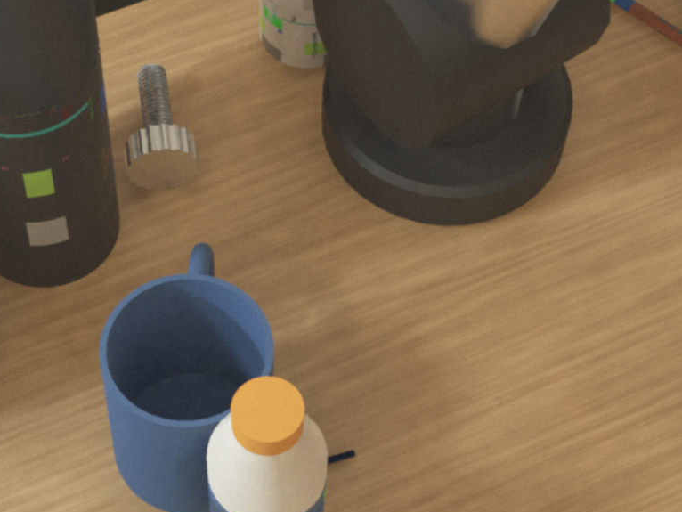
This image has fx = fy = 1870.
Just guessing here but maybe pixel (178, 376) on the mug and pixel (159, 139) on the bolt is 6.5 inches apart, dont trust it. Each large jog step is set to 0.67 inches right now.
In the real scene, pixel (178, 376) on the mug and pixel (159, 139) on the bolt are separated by 4.9 inches, point to point.
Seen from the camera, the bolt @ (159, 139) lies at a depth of 37.7 inches.
